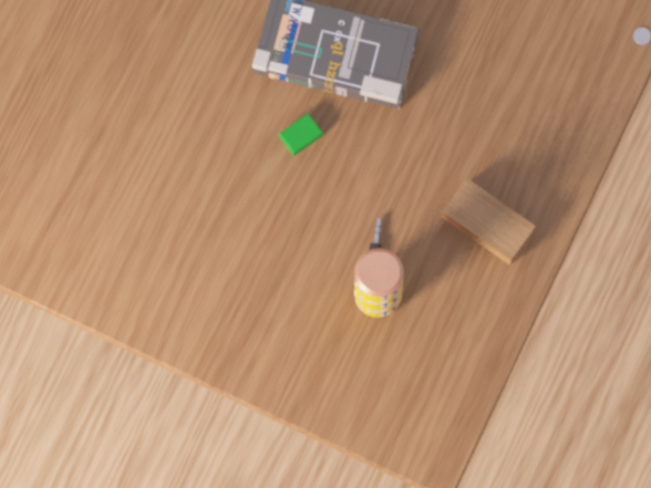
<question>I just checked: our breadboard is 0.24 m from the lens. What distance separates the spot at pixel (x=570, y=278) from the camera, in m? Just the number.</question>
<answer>4.25</answer>
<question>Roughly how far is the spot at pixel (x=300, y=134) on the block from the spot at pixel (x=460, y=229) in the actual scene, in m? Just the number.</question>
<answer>0.21</answer>
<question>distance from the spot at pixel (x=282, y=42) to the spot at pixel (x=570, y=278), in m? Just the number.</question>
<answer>0.91</answer>
